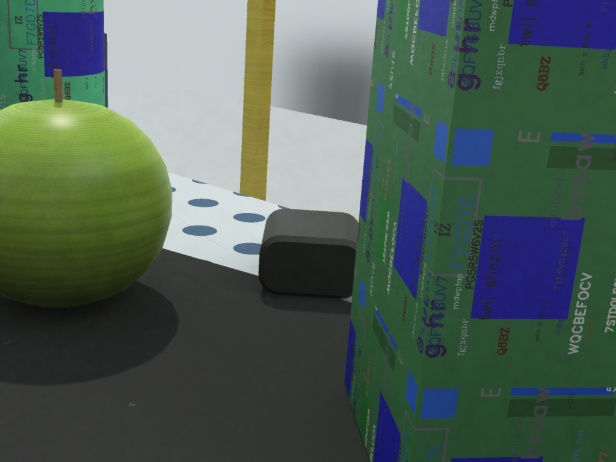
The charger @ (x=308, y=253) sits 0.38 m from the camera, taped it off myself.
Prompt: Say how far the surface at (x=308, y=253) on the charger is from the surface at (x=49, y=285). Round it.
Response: Straight line: 0.12 m.

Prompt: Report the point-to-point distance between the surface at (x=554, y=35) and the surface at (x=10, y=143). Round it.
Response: I get 0.22 m.

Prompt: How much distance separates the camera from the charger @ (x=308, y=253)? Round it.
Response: 0.38 m.

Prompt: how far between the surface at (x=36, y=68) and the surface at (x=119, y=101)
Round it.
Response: I get 7.54 m.

